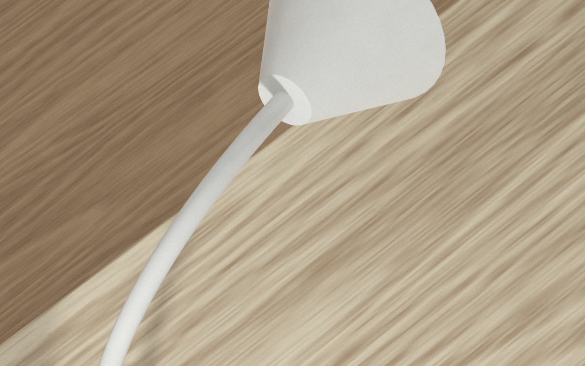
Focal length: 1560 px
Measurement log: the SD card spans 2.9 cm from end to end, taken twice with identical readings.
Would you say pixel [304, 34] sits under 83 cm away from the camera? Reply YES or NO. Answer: NO
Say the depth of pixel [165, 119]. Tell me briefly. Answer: It's about 213.5 cm away.
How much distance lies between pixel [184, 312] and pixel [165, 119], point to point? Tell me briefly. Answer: That's roughly 82.4 cm.
